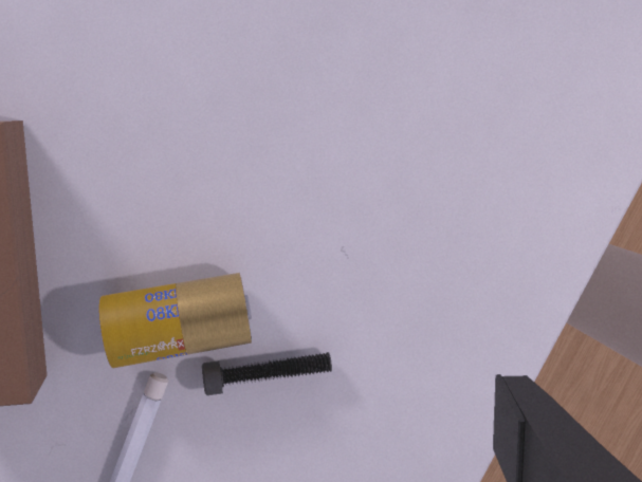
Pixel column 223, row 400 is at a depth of 0.297m.
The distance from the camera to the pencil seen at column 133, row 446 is 0.288m.
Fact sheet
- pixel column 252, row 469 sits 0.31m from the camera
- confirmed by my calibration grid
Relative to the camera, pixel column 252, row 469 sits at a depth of 0.31m.
